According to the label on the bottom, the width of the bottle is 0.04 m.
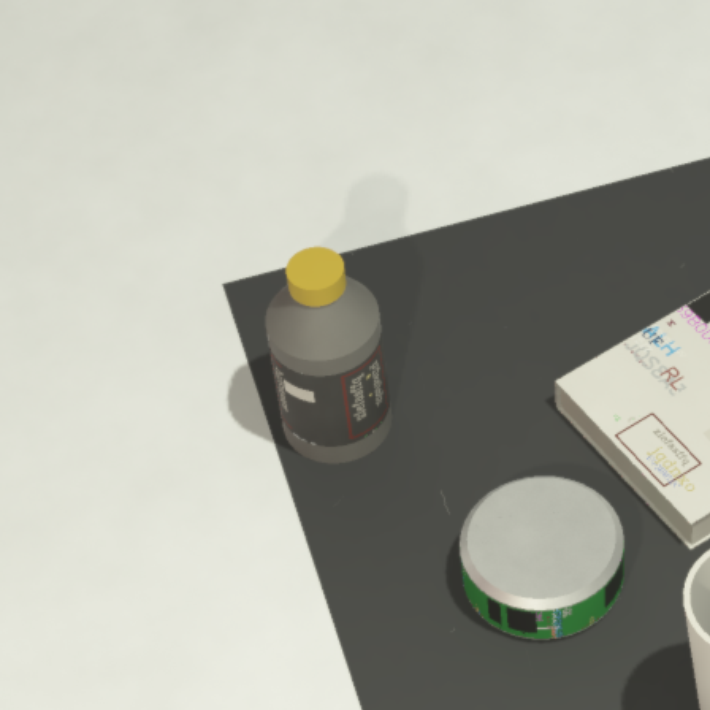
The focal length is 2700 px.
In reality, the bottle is 0.04 m wide.
